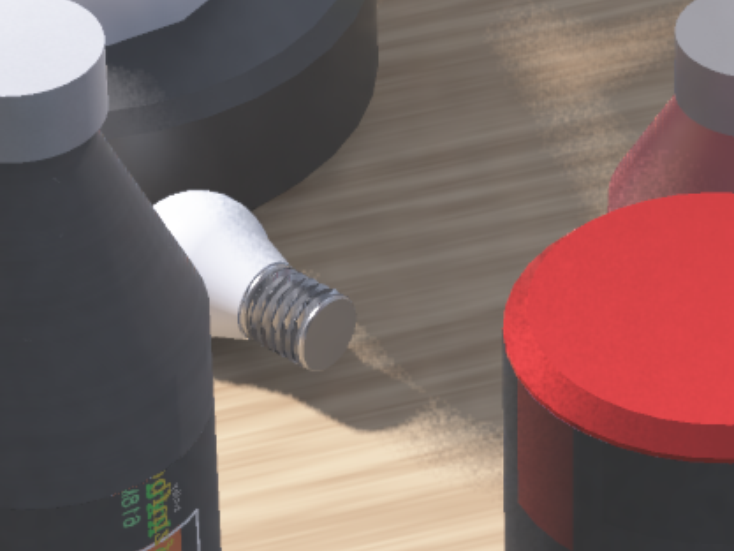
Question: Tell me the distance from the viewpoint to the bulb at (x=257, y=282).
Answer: approx. 115 cm

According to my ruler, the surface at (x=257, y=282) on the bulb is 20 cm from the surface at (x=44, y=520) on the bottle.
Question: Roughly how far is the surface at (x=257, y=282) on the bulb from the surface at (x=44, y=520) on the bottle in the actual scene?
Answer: 20 cm

